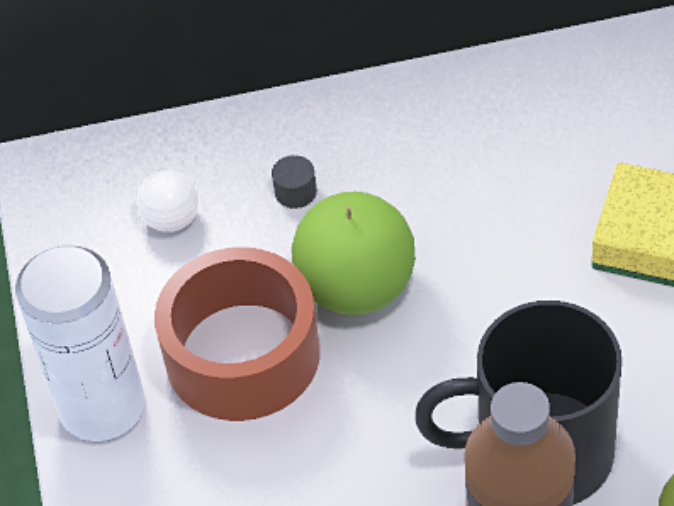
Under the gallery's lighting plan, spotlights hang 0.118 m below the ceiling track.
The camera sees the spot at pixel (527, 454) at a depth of 0.991 m.
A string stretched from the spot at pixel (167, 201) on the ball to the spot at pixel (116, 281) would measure 0.061 m.
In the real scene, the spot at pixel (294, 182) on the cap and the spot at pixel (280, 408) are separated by 0.161 m, point to point.
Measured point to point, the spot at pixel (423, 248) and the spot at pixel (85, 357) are 0.252 m apart.
